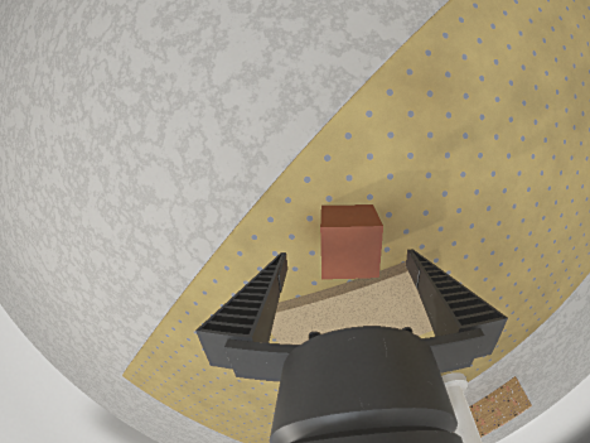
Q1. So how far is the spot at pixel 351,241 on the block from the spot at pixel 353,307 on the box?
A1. Looks like 4.3 inches.

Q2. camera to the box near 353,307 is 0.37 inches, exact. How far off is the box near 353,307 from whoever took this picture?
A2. That 0.37 inches doesn't fit this picture. I'd estimate 11.6 inches.

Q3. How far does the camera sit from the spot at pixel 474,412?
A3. Approximately 59.9 inches.

